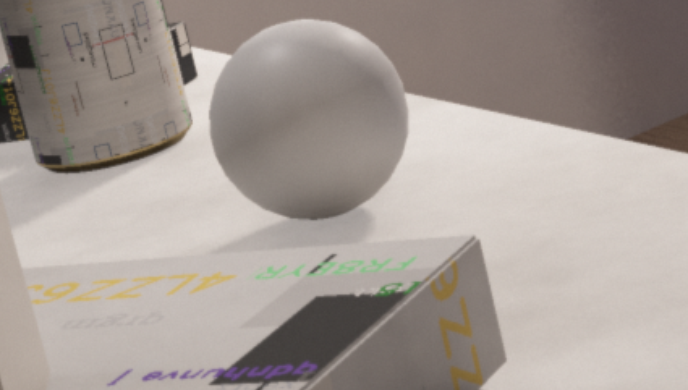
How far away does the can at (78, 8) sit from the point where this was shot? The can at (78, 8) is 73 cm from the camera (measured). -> 73 cm
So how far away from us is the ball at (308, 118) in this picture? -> 59.4 cm
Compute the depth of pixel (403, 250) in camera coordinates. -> 45 cm
